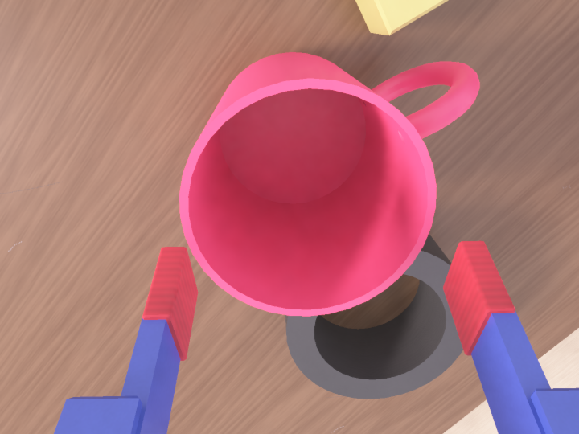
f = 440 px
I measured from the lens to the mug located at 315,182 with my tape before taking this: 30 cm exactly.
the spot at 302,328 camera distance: 28.7 cm
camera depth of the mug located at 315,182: 30 cm
